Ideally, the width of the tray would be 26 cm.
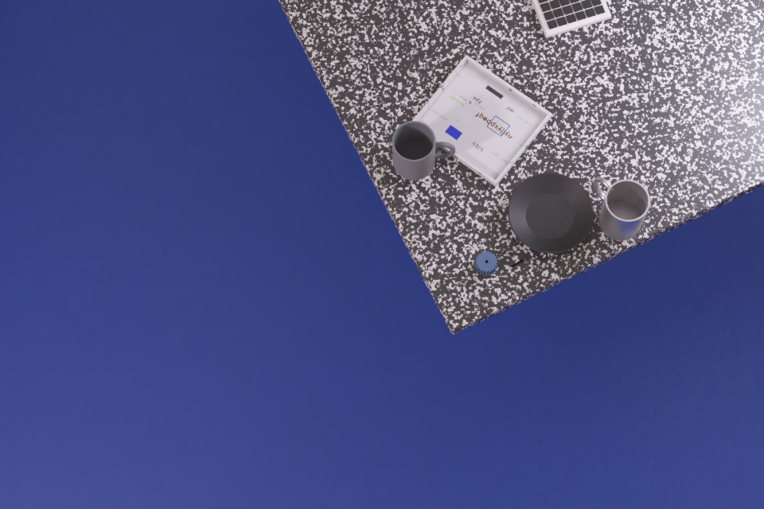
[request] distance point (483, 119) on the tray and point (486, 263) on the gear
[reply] about 29 cm
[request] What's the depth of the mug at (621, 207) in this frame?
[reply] about 279 cm
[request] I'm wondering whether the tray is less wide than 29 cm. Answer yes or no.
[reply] yes
